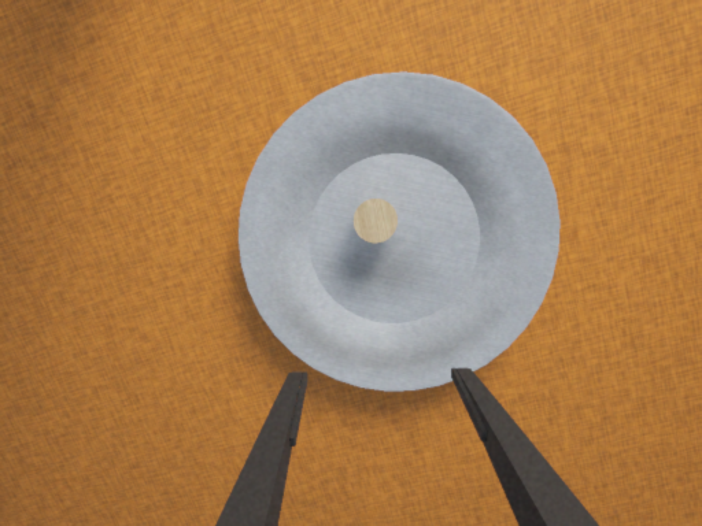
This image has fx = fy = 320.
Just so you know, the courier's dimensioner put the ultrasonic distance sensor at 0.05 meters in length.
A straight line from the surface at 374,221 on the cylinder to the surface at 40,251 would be 0.26 meters long.
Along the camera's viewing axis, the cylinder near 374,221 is 0.21 meters out.
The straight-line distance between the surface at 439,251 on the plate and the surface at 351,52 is 0.15 meters.
